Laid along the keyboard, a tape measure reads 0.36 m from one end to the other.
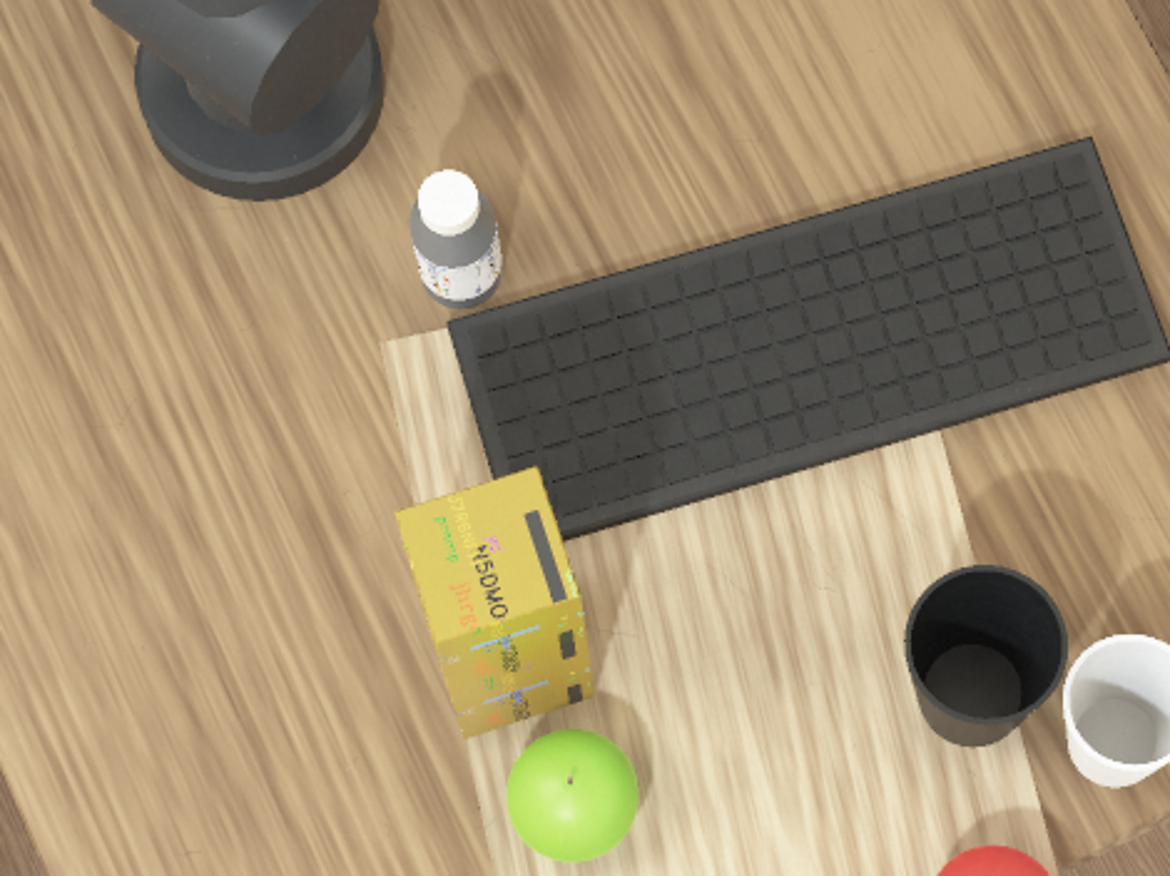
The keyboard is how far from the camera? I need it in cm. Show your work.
Real size ≈ 36.0 cm (as stated)
Opposite edges: (480, 438), (1132, 245)
Apparent size = √((1132 − 480)² + (438 − 245)²) = 680 px
Focal length ≈ 3630 px
Depth = focal length × real size / apparent size = 3630 × 36.0 / 680 = 192.2 cm
